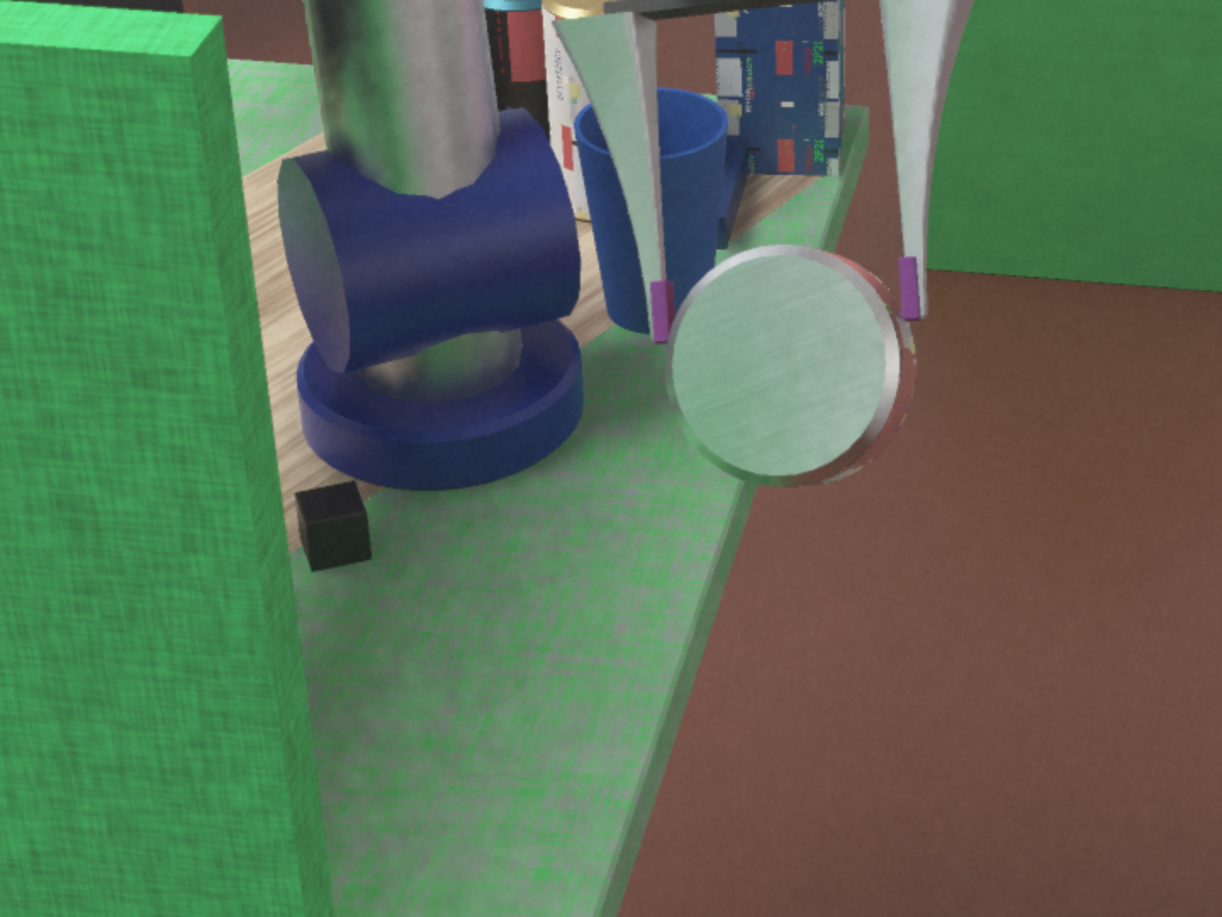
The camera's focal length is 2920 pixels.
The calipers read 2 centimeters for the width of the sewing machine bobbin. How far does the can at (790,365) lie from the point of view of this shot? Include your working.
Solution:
Actual size ~ 8.8 cm
Edge pixels: (666, 365), (915, 365)
Apparent size = 915 - 666 = 249 px
Distance from the camera = focal length * actual size / apparent size = 2920 * 8.8 / 249 = 103.2 cm
